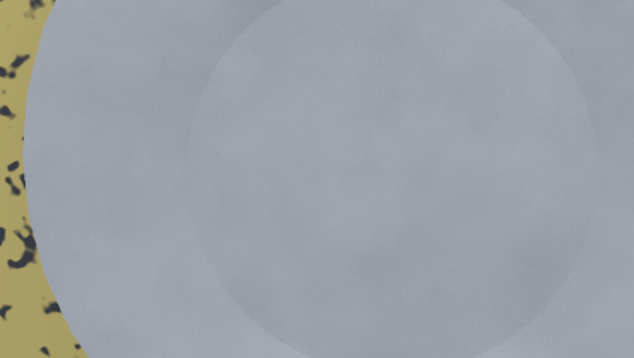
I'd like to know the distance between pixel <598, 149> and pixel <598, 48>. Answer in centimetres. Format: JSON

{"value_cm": 3.3}

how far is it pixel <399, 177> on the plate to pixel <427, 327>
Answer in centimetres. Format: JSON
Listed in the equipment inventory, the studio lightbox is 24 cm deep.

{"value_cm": 5.5}

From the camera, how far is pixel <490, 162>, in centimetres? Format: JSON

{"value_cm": 27.6}

